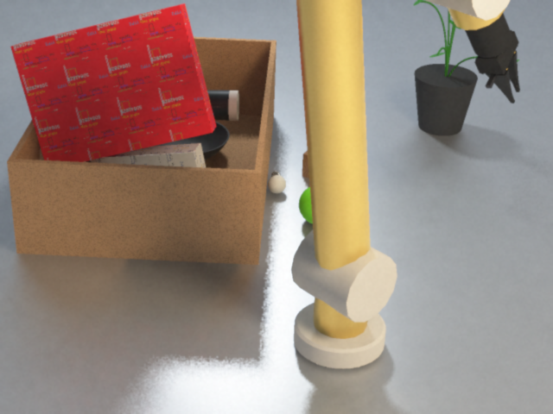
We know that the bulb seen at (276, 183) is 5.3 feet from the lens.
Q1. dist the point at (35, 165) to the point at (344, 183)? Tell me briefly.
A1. I get 1.5 feet.

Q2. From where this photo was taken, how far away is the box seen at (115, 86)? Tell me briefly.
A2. That's 4.8 feet.

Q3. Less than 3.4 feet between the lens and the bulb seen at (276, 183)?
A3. No.

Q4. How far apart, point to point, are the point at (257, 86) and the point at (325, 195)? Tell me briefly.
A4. It comes to 2.4 feet.

